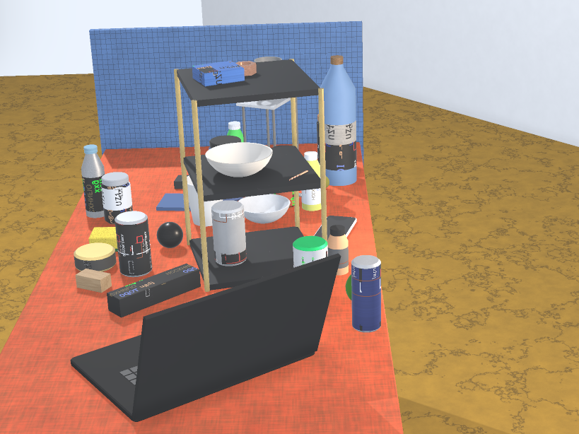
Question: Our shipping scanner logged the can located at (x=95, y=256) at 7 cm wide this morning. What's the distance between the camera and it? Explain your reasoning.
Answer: Actual size: about 7.0 cm, as given
Edges: (74, 260), (115, 255)
Size in pixels = sqrt((115 - 74)^2 + (260 - 255)^2) = 41 px
Focal length: about 1120 px
Distance from the camera = focal length * actual size / size in pixels = 1120 * 7.0 / 41 = 191.2 cm
